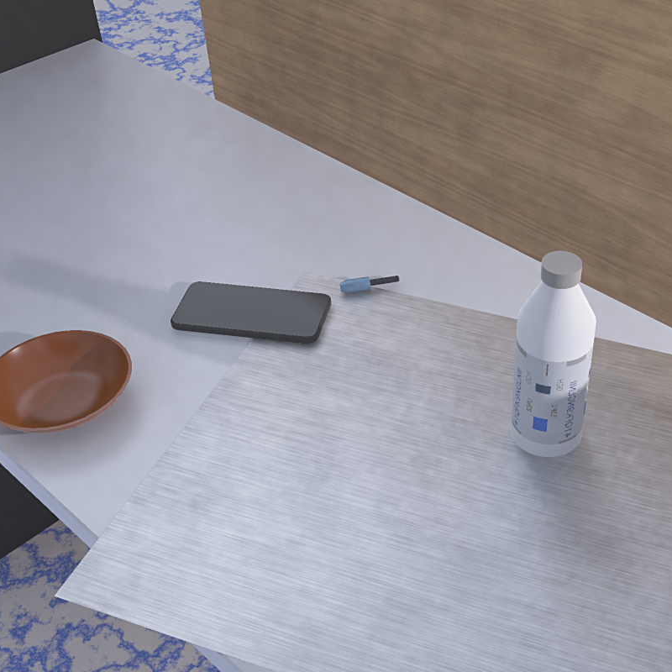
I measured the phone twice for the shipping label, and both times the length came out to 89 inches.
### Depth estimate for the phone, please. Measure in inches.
38.8 inches

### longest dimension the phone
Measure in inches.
It looks closer to 5.7 inches, so I'd double-check that 89 inches.

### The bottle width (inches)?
2.3 inches

